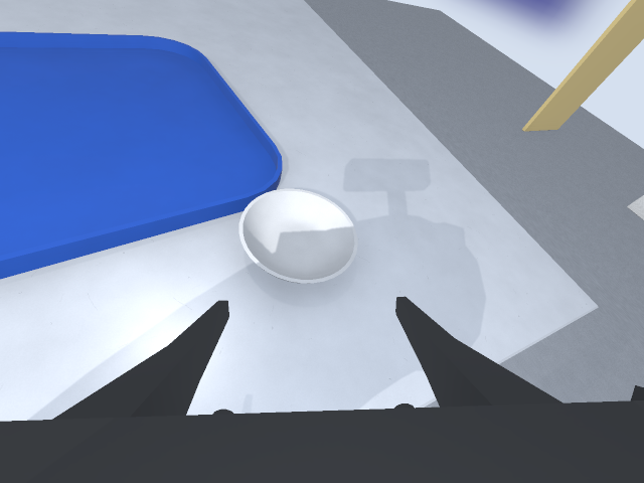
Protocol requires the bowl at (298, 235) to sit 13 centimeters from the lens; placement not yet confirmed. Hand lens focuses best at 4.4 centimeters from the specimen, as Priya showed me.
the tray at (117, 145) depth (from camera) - 29 centimeters
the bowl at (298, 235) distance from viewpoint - 27 centimeters
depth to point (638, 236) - 205 centimeters
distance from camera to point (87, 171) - 26 centimeters
